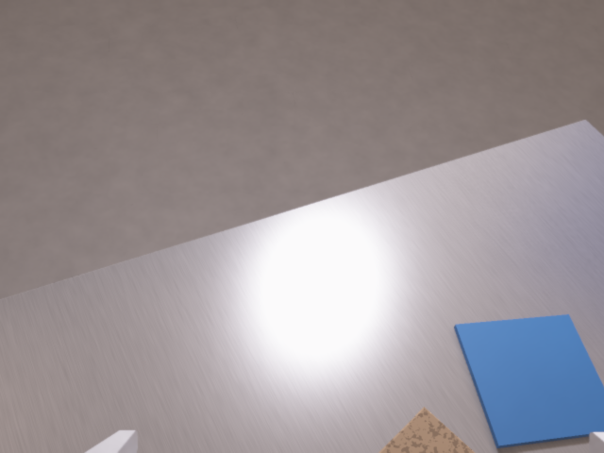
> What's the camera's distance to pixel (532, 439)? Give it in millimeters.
395 mm
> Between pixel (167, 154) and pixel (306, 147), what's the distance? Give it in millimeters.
345 mm
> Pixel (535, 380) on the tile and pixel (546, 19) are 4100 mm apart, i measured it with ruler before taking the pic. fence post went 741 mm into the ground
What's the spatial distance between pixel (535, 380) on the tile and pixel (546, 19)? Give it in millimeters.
4100 mm
